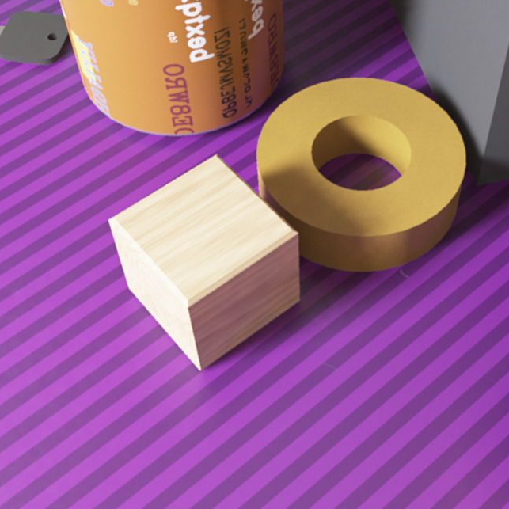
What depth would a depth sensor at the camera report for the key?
35 centimeters.
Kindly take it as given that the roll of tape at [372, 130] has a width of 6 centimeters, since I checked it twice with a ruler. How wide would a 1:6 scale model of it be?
1 centimeter.
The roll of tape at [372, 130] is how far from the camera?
29 centimeters.
